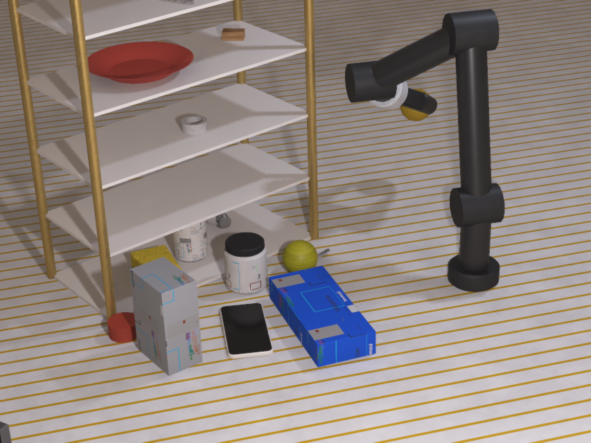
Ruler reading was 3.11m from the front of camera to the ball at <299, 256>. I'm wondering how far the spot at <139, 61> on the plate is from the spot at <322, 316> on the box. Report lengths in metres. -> approx. 0.79 meters
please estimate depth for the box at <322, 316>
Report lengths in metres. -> approx. 2.87 meters
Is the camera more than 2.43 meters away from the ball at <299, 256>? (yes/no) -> yes
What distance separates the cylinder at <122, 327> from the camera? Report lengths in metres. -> approx. 2.89 meters
